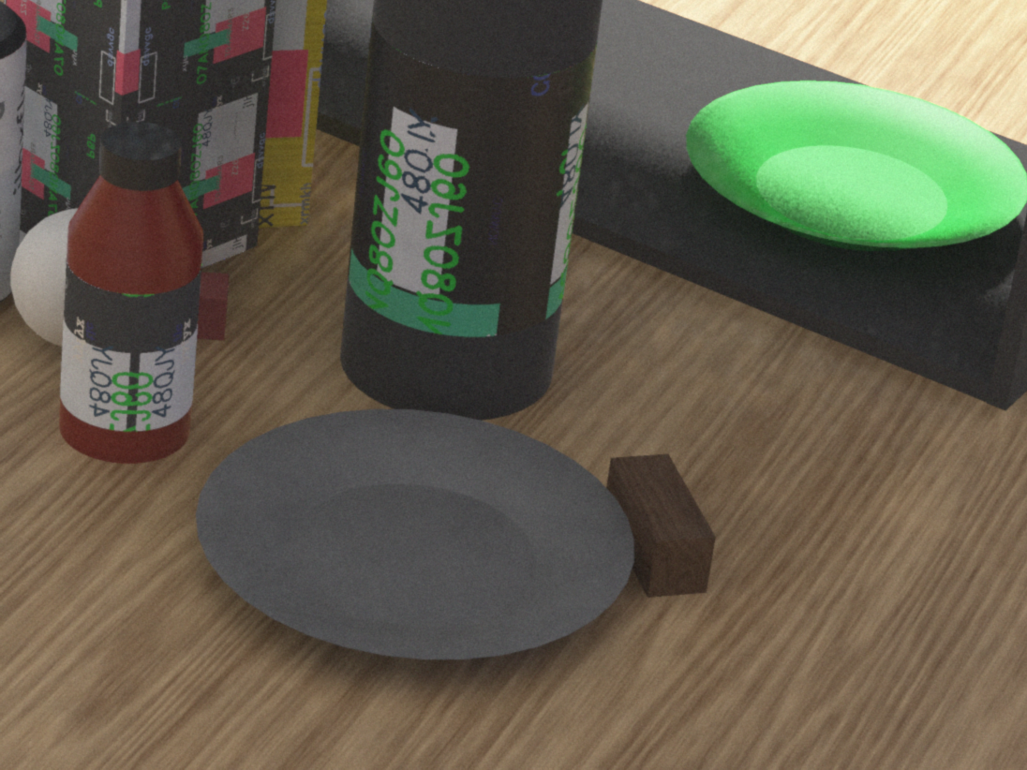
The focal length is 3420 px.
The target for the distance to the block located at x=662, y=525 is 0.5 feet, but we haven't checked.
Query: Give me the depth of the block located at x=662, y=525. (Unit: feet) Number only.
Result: 4.2
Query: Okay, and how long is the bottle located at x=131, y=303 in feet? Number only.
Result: 0.4
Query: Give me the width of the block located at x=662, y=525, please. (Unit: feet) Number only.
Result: 0.1
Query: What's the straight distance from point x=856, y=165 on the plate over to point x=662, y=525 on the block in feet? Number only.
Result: 1.1
